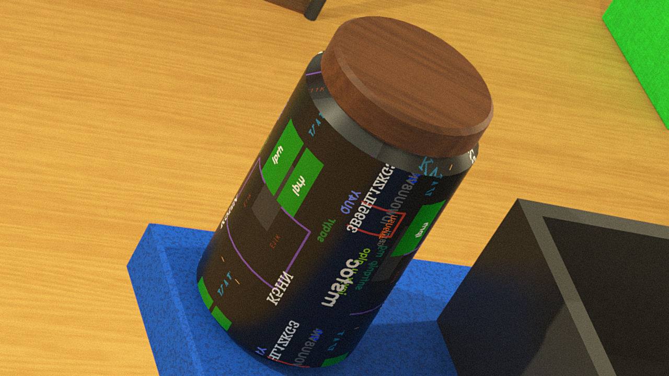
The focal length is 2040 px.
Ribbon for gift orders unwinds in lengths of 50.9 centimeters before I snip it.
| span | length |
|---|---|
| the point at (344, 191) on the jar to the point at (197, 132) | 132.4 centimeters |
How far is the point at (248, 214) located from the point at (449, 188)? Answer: 6.2 centimeters
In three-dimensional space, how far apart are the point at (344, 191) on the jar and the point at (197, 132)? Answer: 132.4 centimeters
